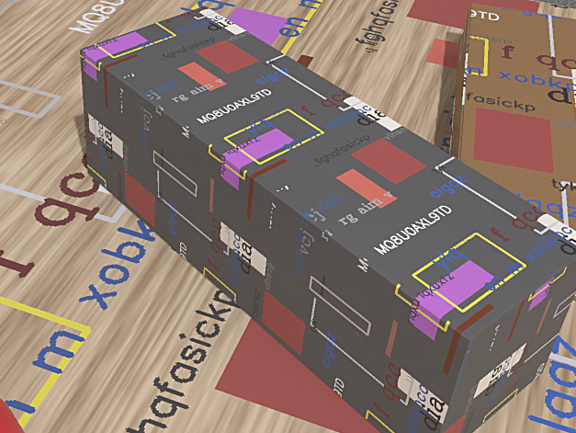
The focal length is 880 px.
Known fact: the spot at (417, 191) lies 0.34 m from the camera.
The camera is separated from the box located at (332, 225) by 0.32 m.
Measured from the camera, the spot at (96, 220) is 0.42 m away.
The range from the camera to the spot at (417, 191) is 0.34 m.
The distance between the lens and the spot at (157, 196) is 0.4 m.
